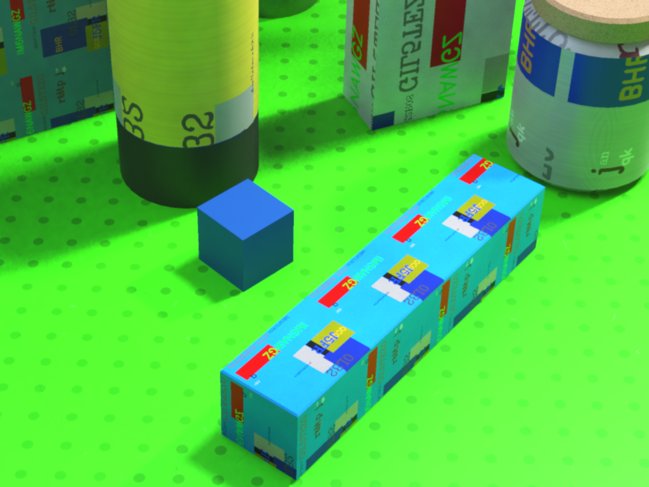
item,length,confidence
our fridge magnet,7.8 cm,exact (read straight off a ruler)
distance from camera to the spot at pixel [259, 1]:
93.5 cm
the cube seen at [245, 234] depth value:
73.2 cm
